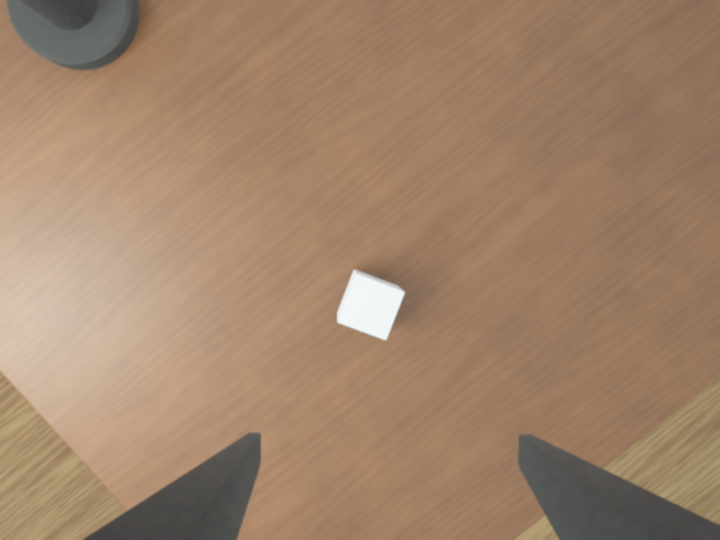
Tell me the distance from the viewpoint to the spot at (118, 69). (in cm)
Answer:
44.3 centimetres
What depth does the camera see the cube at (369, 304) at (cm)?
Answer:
43 centimetres
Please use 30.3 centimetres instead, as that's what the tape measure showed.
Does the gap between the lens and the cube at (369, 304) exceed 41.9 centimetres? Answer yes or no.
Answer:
No
